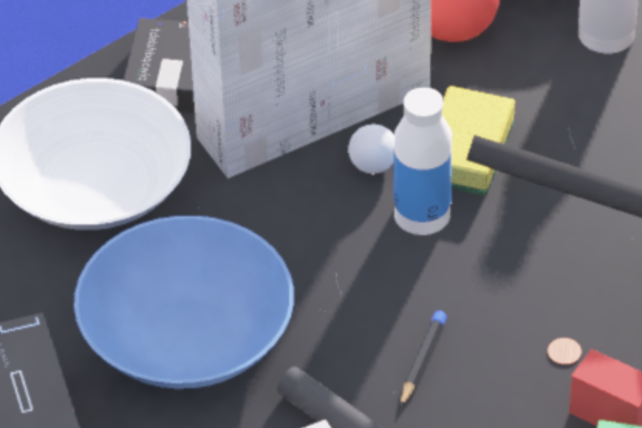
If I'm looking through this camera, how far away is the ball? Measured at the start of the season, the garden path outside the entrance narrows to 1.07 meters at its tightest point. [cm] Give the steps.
Physical size ≈ 3.5 cm
Endpoints: (350, 149), (393, 149)
Size in pixels = 393 - 350 = 43 px
Focal length ≈ 3030 px
Depth = focal length × physical size / size in pixels = 3030 × 3.5 / 43 = 246.6 cm
